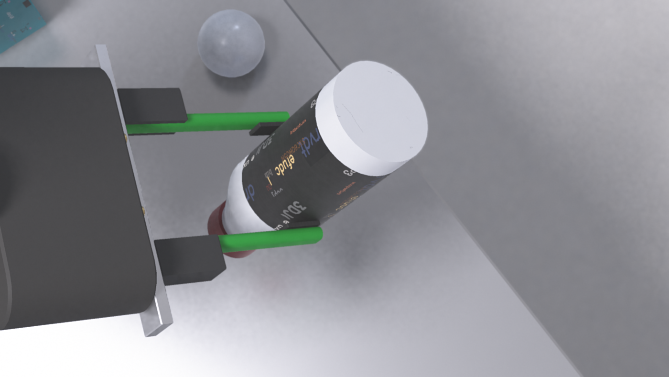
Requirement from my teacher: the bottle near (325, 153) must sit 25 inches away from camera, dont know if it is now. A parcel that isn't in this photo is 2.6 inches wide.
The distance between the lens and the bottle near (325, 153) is 21 inches.
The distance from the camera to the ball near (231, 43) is 30 inches.
